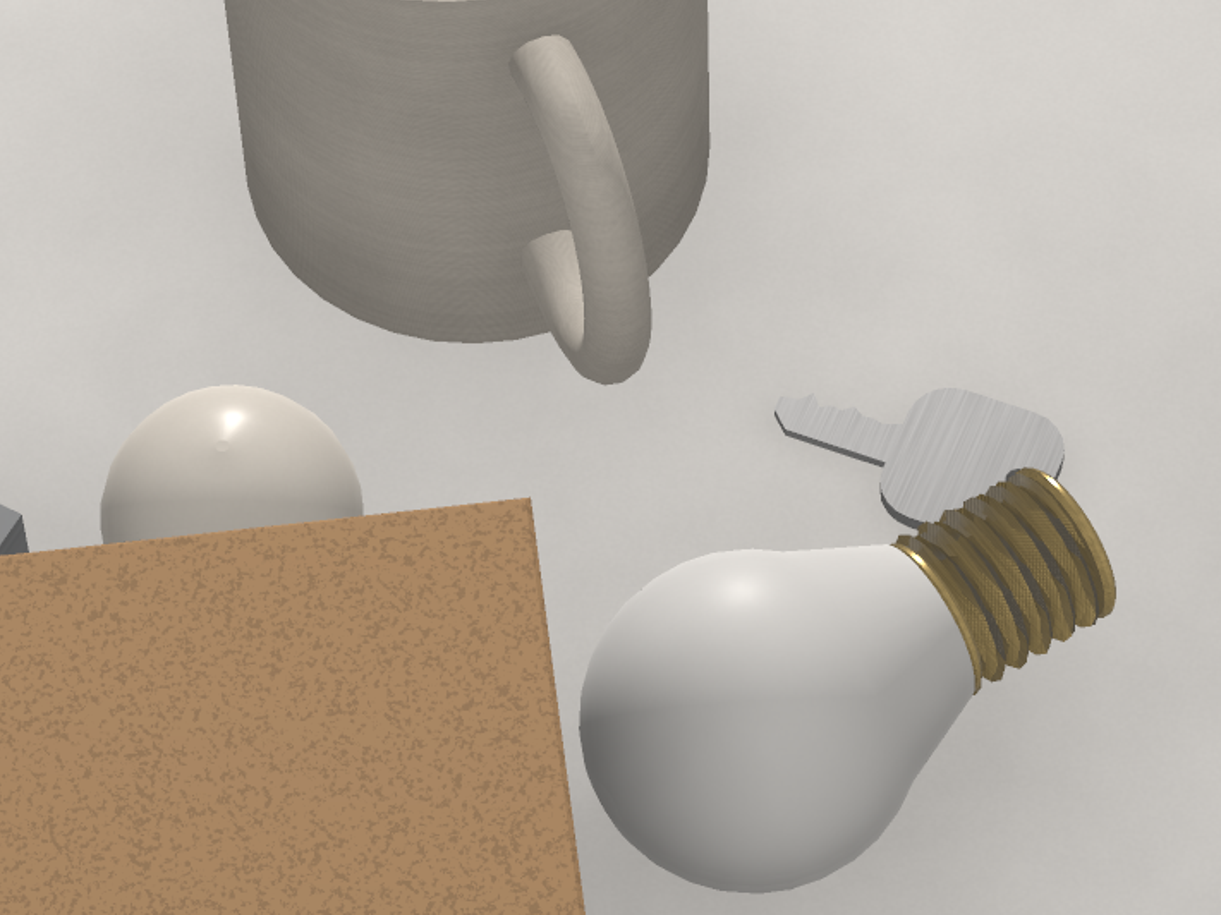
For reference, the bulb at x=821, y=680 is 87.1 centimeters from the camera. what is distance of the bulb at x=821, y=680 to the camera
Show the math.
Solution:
Depth = 87.1 cm (from the question)
So the depth is 87.1 cm.
